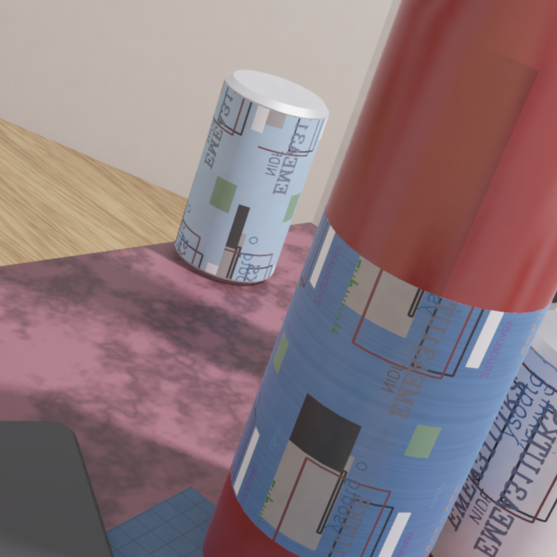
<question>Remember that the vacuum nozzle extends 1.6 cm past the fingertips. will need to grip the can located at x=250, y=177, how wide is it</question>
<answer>around 6.4 cm</answer>
